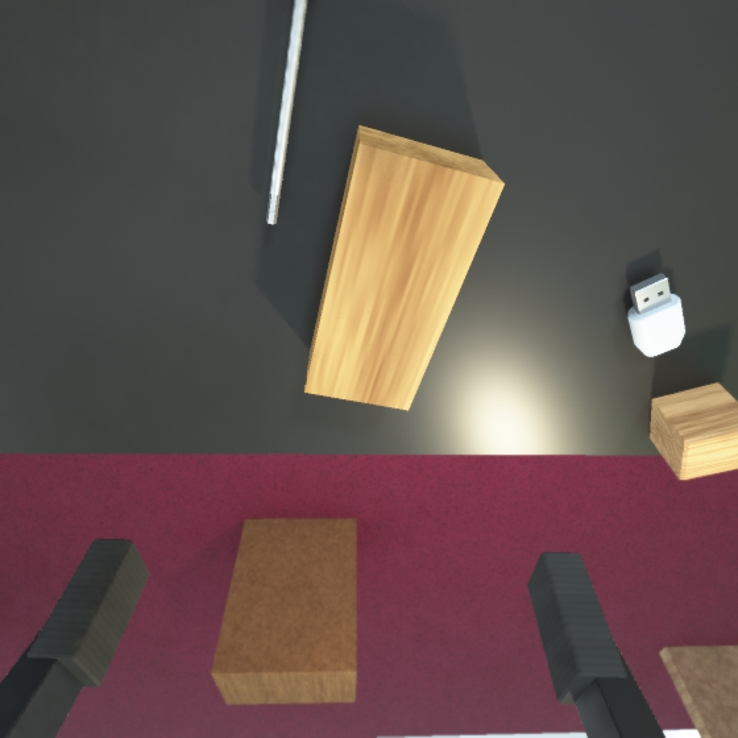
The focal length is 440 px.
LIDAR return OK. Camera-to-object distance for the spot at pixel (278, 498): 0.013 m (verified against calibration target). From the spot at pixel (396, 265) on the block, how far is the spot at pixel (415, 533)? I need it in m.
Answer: 1.732 m.
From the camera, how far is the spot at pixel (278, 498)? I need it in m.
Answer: It looks closer to 1.566 m, so I'd double-check that 0.013 m.
